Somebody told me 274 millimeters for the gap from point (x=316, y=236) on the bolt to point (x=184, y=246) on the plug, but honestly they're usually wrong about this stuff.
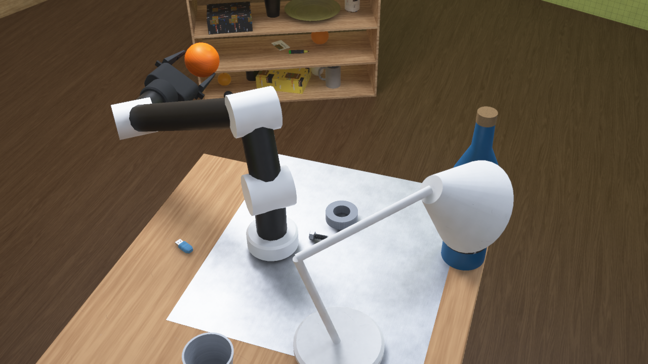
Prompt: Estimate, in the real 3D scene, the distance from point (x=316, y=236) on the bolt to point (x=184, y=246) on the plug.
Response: It comes to 236 millimeters.

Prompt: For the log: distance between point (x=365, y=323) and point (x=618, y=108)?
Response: About 2361 millimeters, straight-line.

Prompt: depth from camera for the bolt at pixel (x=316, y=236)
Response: It's roughly 1201 millimeters from the lens.

